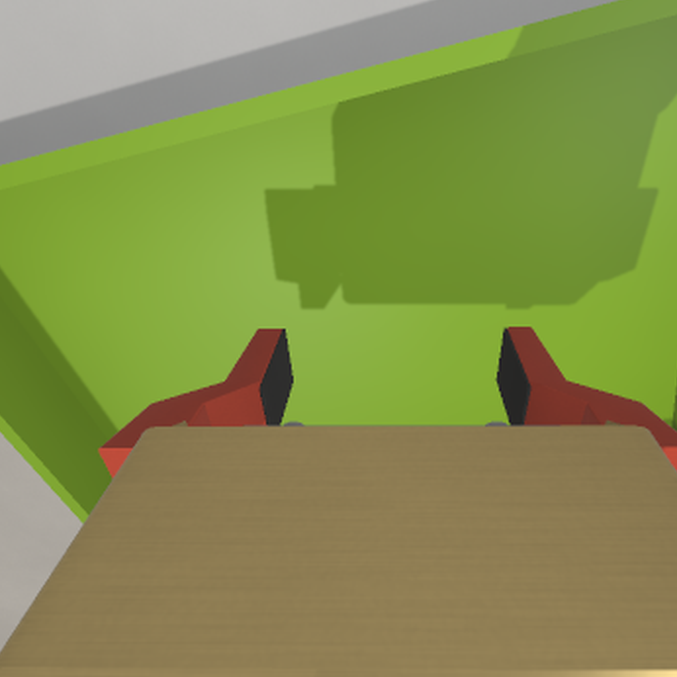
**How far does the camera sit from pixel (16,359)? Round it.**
0.17 m

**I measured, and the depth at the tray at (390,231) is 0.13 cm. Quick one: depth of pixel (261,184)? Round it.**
0.13 m

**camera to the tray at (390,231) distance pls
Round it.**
0.13 cm can't be right. It looks like about 0.13 m.

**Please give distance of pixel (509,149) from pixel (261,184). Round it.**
0.07 m

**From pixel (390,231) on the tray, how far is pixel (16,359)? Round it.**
0.14 m

